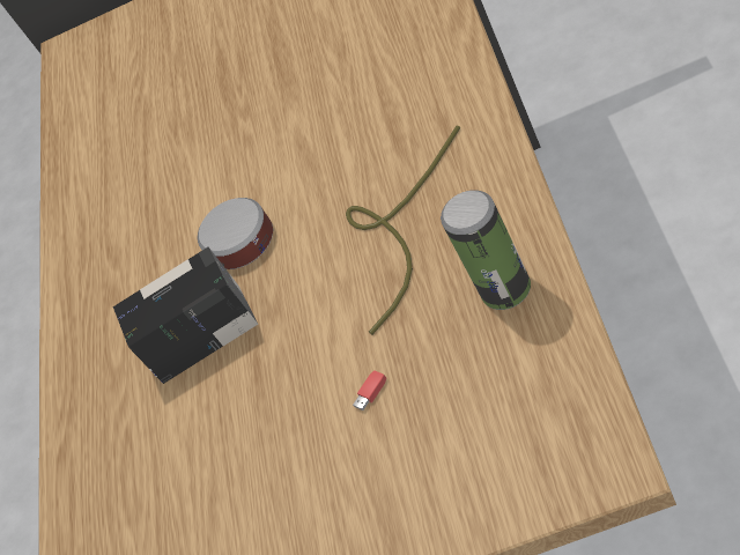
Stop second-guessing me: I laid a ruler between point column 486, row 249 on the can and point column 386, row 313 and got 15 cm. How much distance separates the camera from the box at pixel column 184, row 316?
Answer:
116 cm.
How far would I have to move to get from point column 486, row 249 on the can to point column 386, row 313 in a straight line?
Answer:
15 cm.
